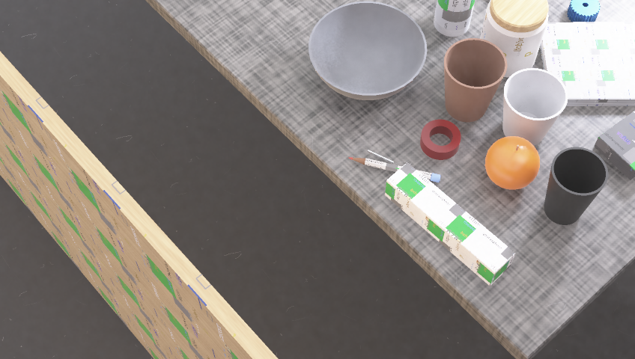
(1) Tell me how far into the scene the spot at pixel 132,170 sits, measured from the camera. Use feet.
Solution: 6.6ft
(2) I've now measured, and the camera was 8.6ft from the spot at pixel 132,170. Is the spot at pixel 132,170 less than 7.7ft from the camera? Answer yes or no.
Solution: no
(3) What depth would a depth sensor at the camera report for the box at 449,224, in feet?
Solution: 5.2ft
